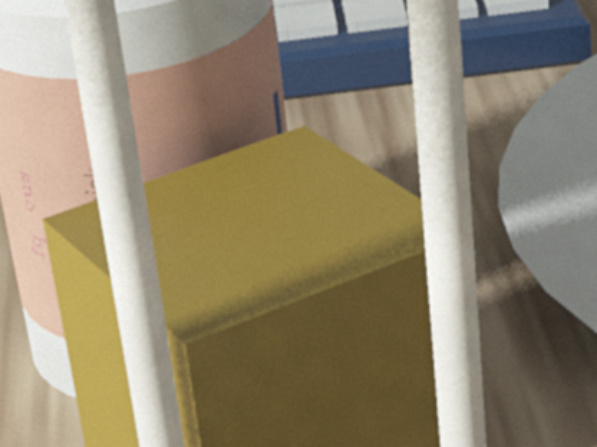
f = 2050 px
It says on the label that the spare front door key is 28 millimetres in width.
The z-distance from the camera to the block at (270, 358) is 351 millimetres.
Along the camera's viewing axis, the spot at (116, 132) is 283 millimetres out.
